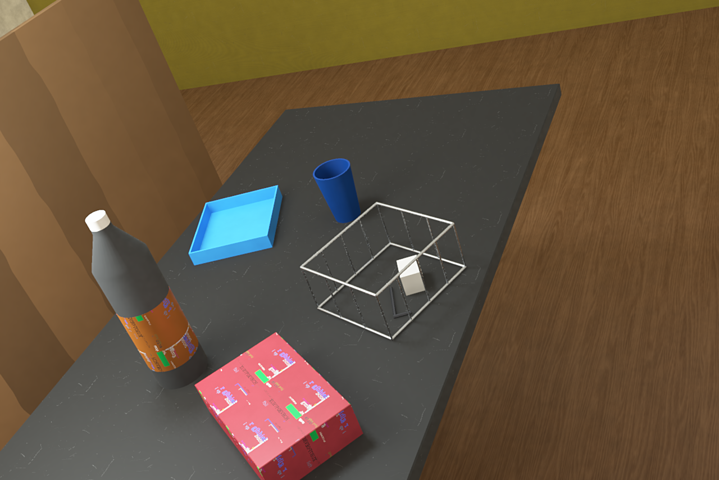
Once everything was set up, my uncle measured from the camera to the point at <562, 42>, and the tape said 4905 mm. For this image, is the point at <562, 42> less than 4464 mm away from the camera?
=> no
